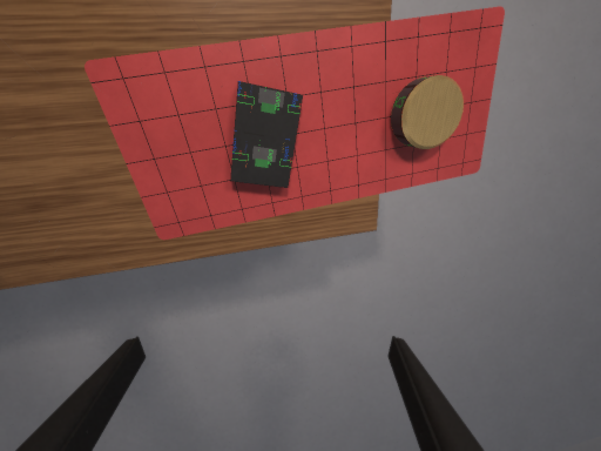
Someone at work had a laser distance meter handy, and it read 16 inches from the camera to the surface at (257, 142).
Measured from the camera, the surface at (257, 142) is 16 inches away.
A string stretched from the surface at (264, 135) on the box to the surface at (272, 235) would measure 8 inches.
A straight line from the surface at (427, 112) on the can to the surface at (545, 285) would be 131 inches long.
